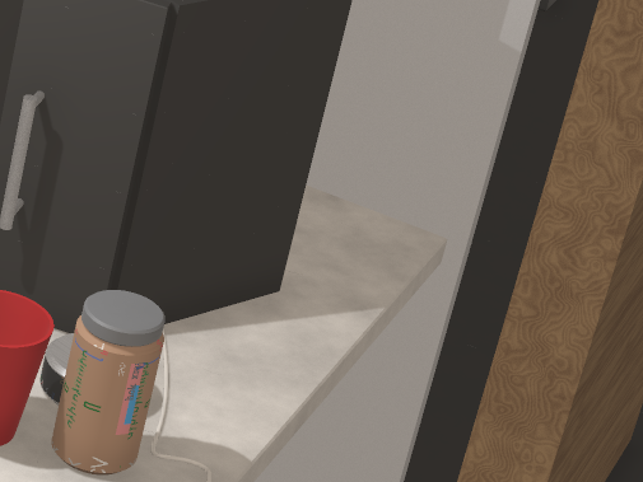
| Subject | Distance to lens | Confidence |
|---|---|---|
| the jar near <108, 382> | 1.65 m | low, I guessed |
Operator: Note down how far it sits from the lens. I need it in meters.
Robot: around 2.26 m
